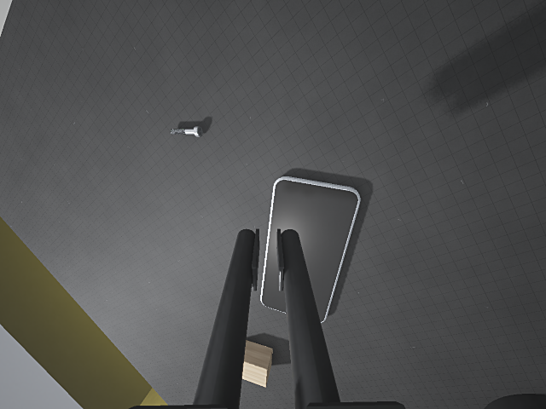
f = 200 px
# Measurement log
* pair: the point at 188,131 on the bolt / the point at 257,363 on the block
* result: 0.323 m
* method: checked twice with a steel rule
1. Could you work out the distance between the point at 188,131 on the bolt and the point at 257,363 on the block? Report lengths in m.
0.323 m
